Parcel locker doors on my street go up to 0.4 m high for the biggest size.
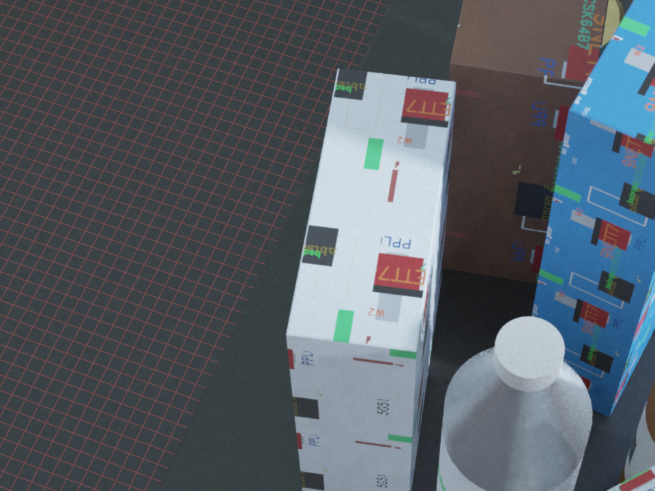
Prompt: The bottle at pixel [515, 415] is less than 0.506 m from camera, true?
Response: No

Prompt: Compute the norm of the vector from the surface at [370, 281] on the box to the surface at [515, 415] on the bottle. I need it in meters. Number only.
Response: 0.089

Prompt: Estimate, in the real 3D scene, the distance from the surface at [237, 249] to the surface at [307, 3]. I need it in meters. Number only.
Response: 0.383

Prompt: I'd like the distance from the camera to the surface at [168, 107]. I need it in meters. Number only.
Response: 2.009

